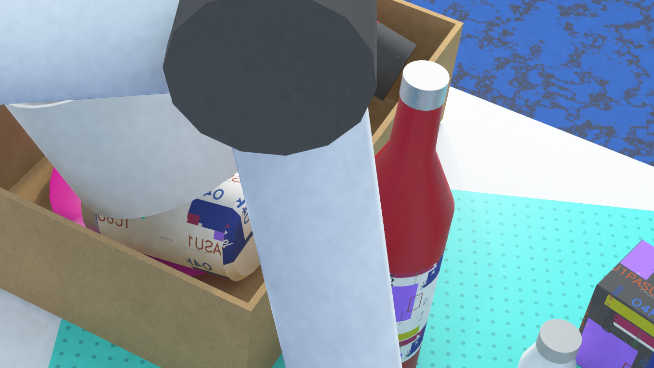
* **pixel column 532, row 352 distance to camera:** 85.8 cm
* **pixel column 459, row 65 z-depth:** 253.5 cm
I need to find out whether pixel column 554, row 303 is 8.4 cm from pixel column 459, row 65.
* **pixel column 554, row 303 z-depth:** 103.3 cm
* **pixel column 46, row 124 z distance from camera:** 84.4 cm
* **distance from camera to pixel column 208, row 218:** 92.9 cm
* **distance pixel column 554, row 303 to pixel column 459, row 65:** 154.6 cm
